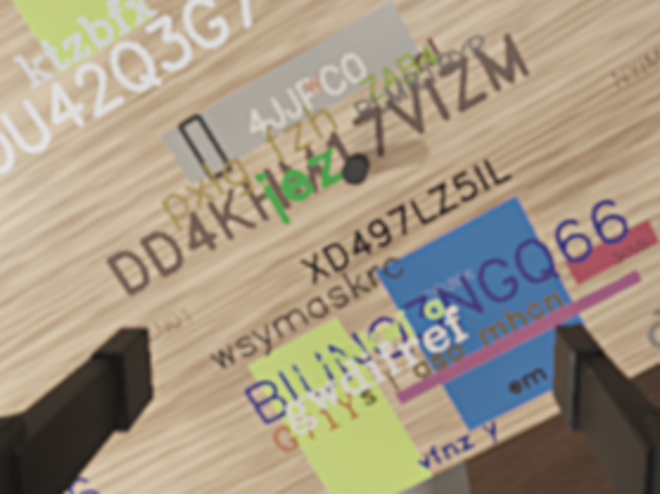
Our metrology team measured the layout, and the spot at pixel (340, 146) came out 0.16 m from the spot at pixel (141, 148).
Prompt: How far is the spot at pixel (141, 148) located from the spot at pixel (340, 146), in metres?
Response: It's 0.16 m, as stated.

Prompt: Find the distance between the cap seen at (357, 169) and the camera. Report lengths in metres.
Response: That's 0.478 m.

